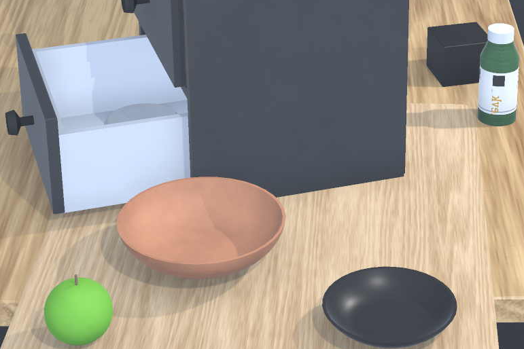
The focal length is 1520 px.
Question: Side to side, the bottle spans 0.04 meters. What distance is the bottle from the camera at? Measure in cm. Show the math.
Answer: True span ≈ 4.0 cm (your figure)
Edge pixels: (479, 73), (518, 75)
Span in pixels = √((518 - 479)² + (75 - 73)²) = 39 px
Depth = focal length × true span / span in pixels = 1520 × 4.0 / 39 = 155.9 cm
